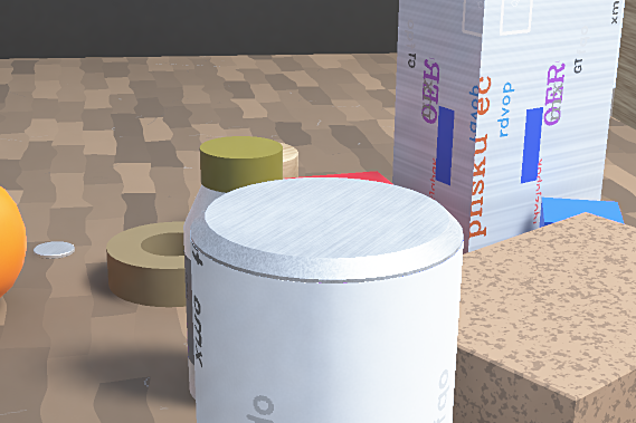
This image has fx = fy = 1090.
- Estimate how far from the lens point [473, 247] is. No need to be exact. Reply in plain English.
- Point [473, 247] has a depth from the camera of 53 cm.
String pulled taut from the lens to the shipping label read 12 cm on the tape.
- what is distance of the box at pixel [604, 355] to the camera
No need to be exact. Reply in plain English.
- The depth of the box at pixel [604, 355] is 36 cm.
